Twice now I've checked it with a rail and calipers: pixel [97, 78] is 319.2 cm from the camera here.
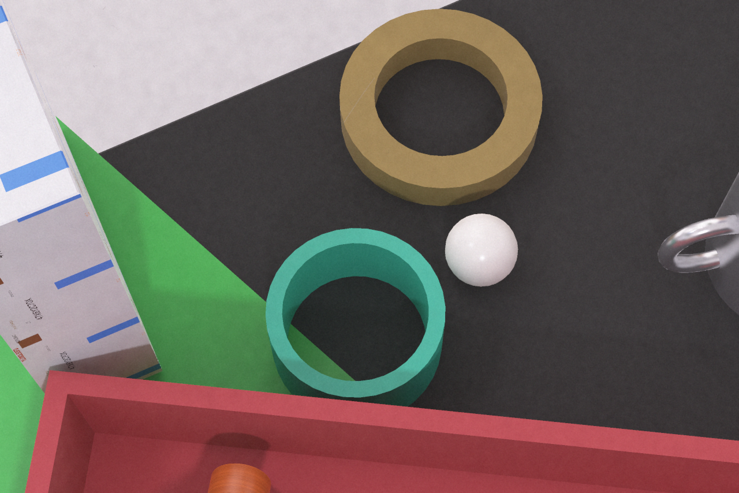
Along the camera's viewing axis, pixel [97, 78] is 319.2 cm out.
